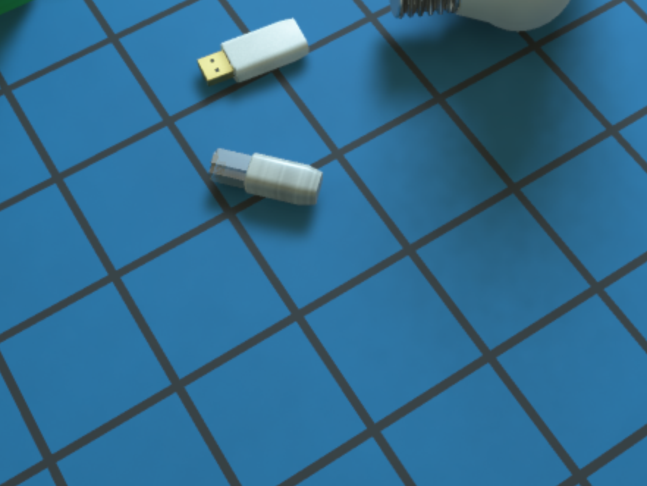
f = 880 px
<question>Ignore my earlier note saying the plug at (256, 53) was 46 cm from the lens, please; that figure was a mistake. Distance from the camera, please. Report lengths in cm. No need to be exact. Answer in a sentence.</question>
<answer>The distance from the camera to the plug at (256, 53) is 37 cm.</answer>
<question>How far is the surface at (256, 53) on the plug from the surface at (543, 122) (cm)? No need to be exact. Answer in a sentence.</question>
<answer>The direct distance between the surface at (256, 53) on the plug and the surface at (543, 122) works out to 12 cm.</answer>
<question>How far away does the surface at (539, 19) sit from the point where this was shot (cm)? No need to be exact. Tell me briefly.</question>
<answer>The depth at the surface at (539, 19) is 37 cm.</answer>
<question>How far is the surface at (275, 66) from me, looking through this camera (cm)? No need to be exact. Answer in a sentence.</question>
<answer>The camera sees the surface at (275, 66) at a depth of 37 cm.</answer>
